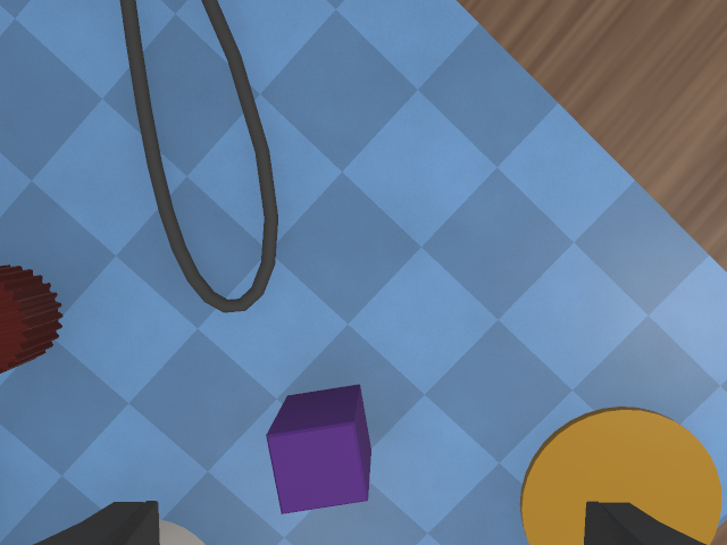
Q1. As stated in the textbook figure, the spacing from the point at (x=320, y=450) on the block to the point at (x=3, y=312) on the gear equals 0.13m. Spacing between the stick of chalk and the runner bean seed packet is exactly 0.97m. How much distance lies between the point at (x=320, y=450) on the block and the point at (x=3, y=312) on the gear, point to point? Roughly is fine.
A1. 0.13m

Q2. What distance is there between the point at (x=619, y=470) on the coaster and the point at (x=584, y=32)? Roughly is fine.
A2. roughly 0.18m

